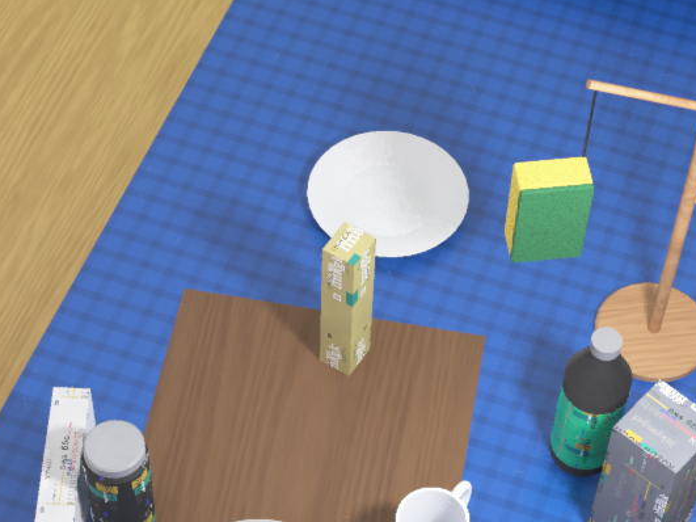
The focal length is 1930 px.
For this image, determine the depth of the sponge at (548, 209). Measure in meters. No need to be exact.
About 1.8 metres
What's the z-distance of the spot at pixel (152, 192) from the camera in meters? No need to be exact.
About 2.2 metres
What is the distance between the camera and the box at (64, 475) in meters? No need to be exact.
About 1.9 metres
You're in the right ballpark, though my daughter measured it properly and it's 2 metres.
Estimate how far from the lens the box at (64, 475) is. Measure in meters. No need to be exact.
2 metres
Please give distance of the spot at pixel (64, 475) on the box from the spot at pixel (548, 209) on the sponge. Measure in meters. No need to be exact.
About 0.6 metres
